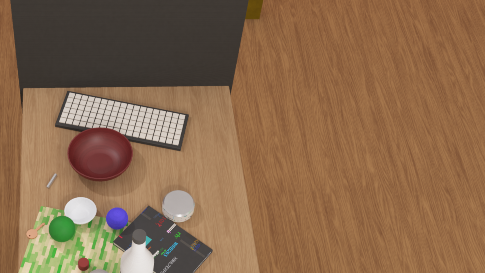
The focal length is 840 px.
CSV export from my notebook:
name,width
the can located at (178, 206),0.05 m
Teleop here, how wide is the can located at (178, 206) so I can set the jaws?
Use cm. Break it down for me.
True span: about 5.0 cm, as given
There's nothing to calculate: the width is 5.0 cm.
